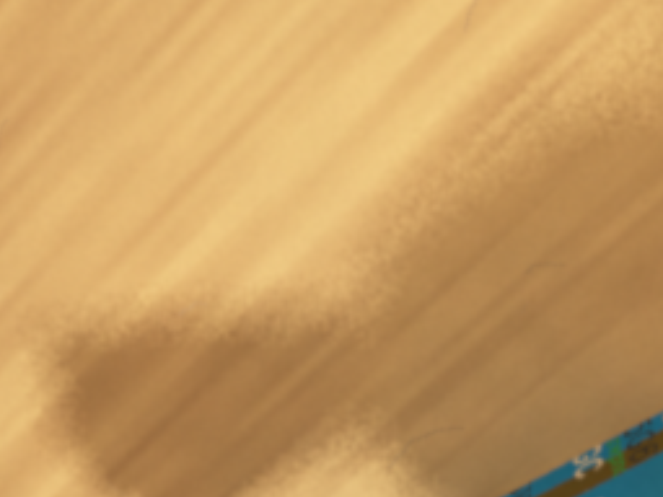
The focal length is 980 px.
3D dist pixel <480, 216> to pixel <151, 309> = 2 in.
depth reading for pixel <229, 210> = 5 in.
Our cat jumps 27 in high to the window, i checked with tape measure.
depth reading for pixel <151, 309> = 6 in.
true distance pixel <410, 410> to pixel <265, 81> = 2 in.
